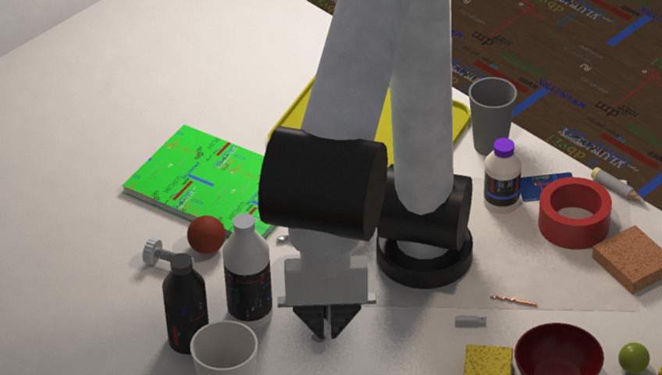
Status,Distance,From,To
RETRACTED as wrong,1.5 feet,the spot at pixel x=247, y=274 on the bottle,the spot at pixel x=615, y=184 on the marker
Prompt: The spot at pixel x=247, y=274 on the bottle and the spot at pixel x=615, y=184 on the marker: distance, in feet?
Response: roughly 2 feet

